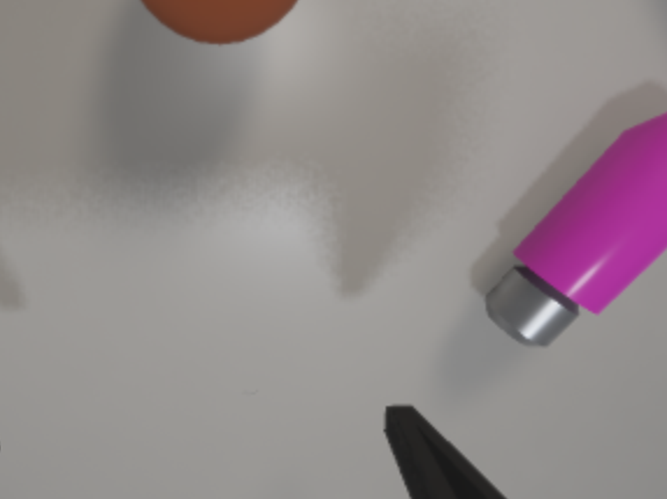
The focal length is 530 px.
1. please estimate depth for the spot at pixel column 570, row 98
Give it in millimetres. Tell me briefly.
It's about 121 mm away.
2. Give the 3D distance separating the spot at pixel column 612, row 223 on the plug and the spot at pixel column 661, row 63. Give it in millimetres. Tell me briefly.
They're about 36 mm apart.
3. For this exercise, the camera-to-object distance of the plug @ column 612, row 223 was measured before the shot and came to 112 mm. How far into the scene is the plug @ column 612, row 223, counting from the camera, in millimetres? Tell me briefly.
It's 112 mm away.
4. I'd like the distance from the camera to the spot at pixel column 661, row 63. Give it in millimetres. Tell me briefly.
Depth: 119 mm.
